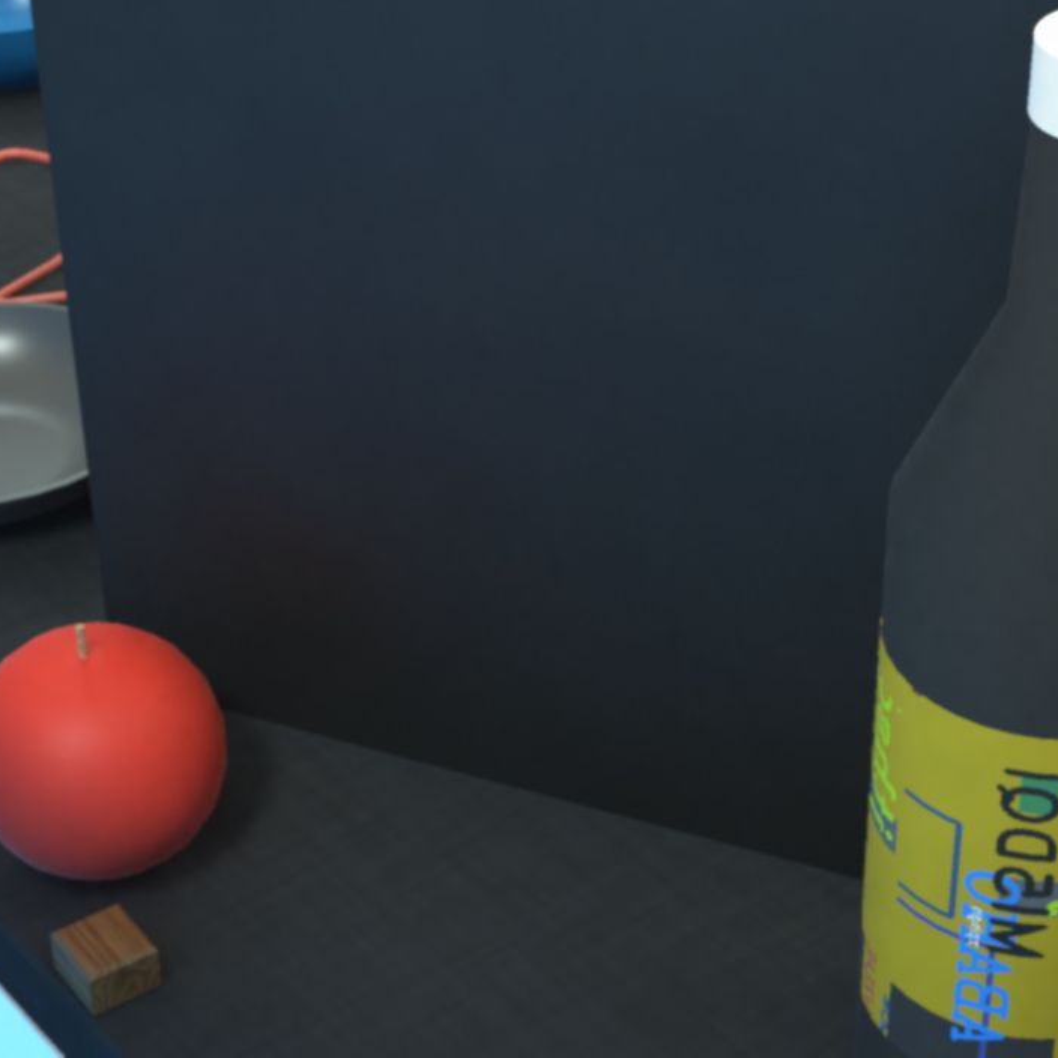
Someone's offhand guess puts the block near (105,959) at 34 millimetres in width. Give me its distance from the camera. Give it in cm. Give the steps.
Actual size ~ 2.4 cm
Opposite edges: (65, 977), (147, 939)
Apparent size = sqrt((147 - 65)**2 + (977 - 939)**2) = 90 px
Focal length ~ 2890 px
Distance = focal length * actual size / apparent size = 2890 * 2.4 / 90 = 77.1 cm
